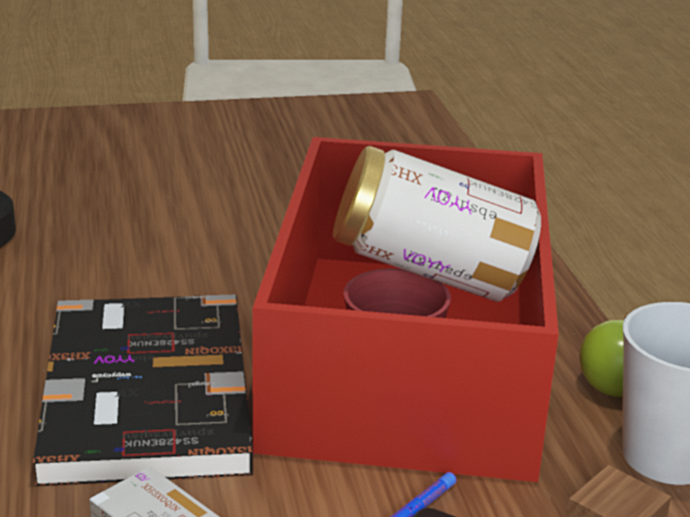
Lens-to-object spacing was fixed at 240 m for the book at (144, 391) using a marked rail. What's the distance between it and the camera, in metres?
240 m can't be right. It looks like about 0.876 m.
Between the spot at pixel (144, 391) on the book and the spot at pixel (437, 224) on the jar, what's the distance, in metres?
approximately 0.247 m
